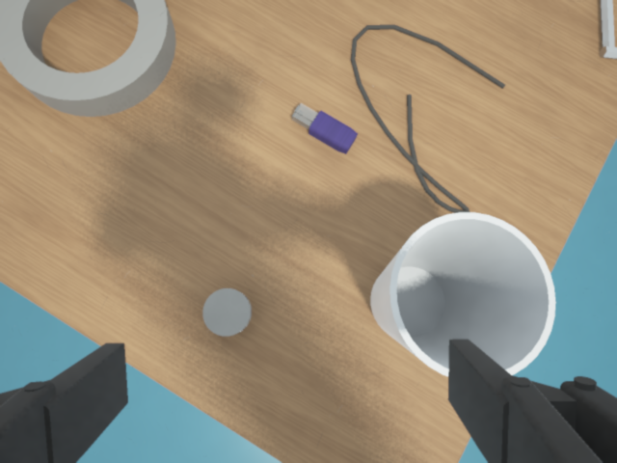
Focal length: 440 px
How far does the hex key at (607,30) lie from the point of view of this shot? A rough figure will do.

~34 centimetres.

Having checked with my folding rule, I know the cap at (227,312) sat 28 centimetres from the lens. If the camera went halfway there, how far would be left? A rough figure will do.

14 centimetres.

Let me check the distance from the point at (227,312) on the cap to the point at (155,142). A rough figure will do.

~13 centimetres.

